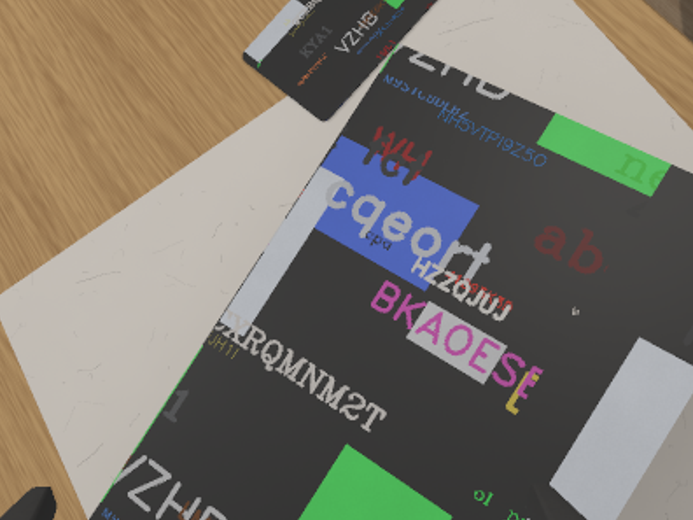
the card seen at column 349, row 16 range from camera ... 0.293 m
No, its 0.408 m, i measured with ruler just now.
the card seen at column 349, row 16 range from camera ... 0.408 m
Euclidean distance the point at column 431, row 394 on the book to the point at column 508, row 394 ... 0.035 m
